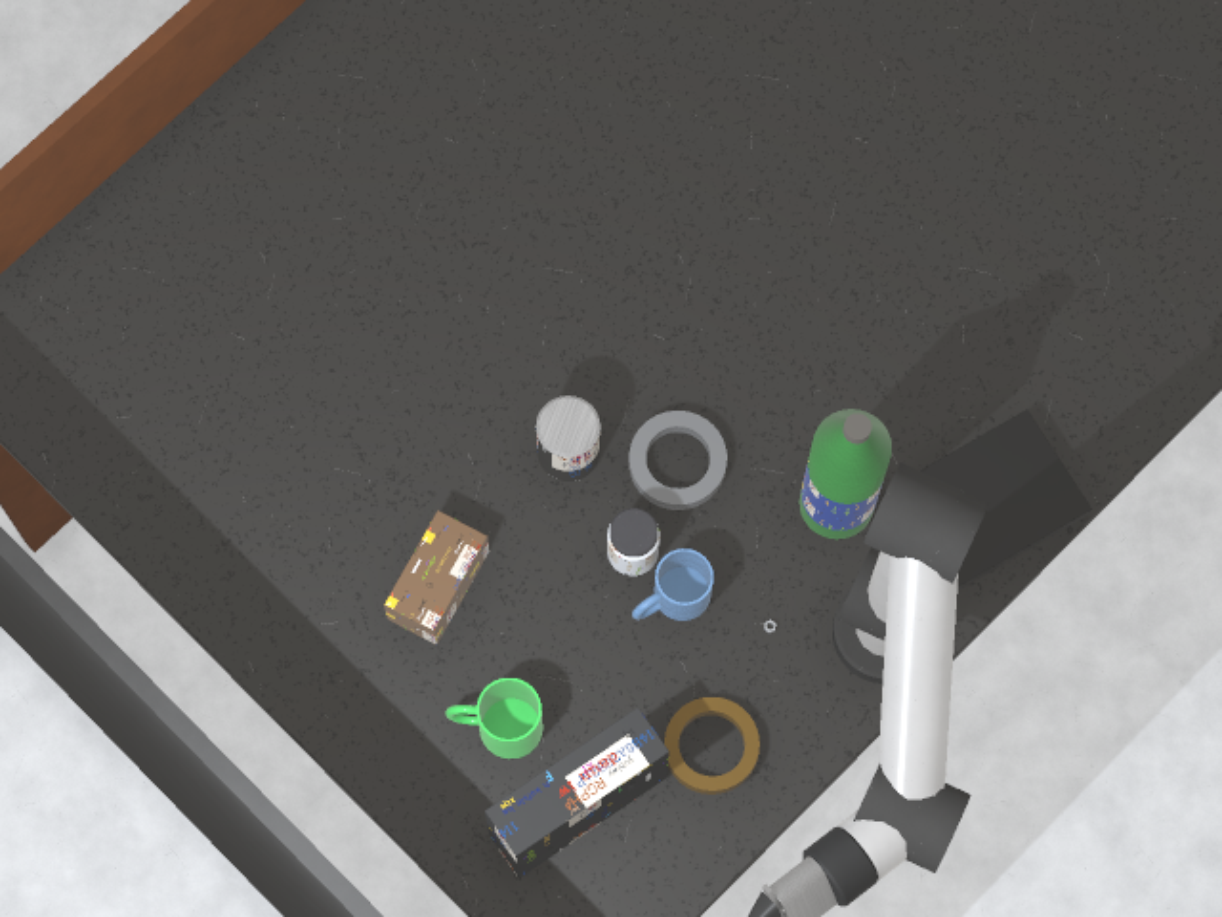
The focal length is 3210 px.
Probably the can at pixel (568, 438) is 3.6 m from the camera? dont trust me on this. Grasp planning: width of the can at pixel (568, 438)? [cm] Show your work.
Distance from the camera ≈ 367.3 cm
Endpoints: (537, 438), (598, 438)
Size in pixels = 598 - 537 = 61 px
Physical size = distance from the camera * size in pixels / focal length = 367.3 * 61 / 3210 = 7.0 cm
